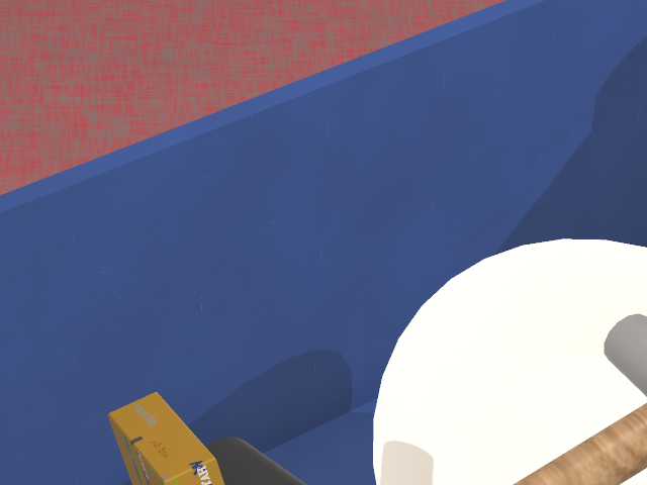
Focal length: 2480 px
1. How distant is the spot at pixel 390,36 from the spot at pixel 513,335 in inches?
64.4 inches.
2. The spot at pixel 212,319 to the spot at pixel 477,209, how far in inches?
6.8 inches.
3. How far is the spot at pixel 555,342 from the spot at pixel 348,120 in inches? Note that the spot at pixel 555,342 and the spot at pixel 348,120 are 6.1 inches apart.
6.1 inches.
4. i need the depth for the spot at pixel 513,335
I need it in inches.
48.3 inches.
